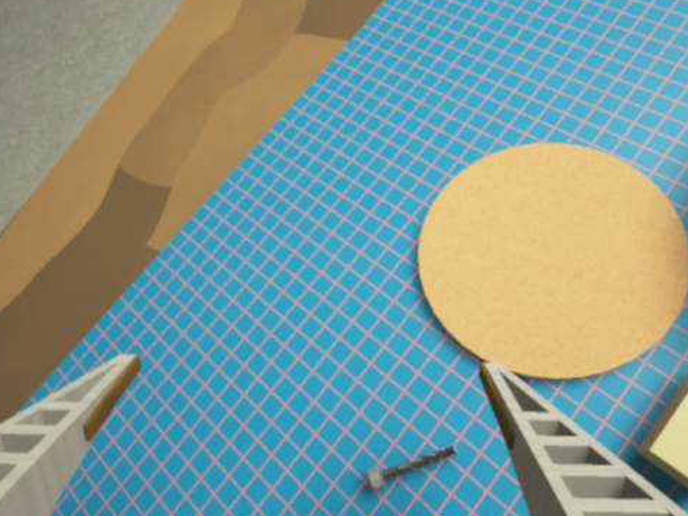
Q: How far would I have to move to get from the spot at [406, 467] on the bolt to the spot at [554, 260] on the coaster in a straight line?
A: 96 mm.
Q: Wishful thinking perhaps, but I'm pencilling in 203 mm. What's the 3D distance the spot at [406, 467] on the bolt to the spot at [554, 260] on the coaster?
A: 96 mm.
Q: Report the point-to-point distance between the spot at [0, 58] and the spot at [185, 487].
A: 2434 mm.
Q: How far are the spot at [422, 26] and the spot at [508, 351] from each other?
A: 175 mm.
